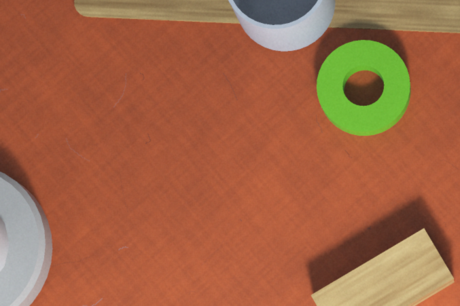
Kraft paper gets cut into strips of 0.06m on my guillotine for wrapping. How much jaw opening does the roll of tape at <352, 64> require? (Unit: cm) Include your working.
Distance from the camera ≈ 162.2 cm
Edge pixels: (320, 102), (408, 73)
Size in pixels = √((408 − 320)² + (102 − 73)²) = 93 px
Focal length ≈ 2110 px
Actual size = distance from the camera × size in pixels ÷ focal length = 162.2 × 93 ÷ 2110 = 7.1 cm
